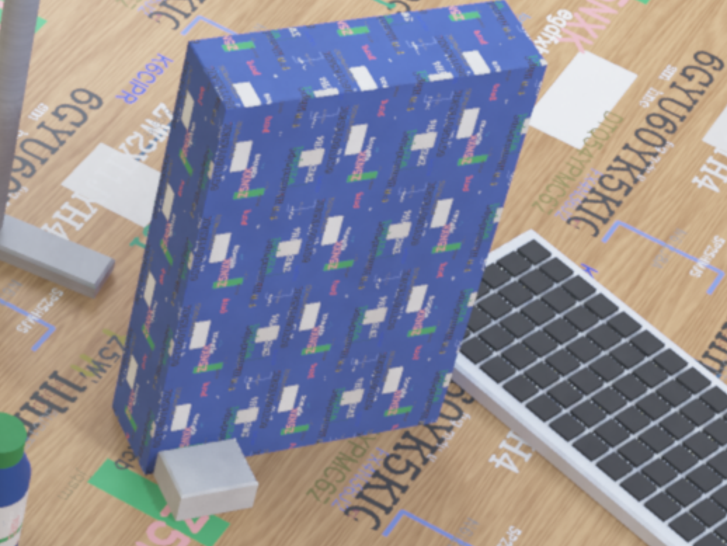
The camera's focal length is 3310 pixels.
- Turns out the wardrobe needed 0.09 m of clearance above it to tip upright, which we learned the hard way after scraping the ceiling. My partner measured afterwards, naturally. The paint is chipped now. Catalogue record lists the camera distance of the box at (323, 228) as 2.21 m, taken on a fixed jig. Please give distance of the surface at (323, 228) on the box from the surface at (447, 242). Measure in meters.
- 0.11 m.
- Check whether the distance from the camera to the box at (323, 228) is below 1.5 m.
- No.
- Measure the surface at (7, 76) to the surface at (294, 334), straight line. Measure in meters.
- 0.28 m.
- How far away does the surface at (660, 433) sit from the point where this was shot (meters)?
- 2.43 m.
